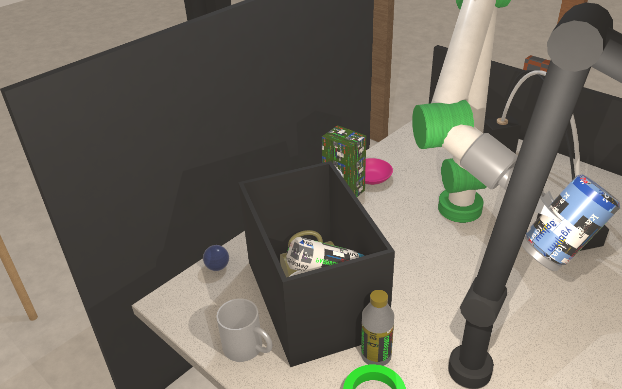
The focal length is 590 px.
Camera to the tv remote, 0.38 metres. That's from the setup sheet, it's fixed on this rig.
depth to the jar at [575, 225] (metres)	0.93
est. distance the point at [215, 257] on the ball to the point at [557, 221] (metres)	0.68
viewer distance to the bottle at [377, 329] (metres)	1.02
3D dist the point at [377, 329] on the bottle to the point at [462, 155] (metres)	0.34
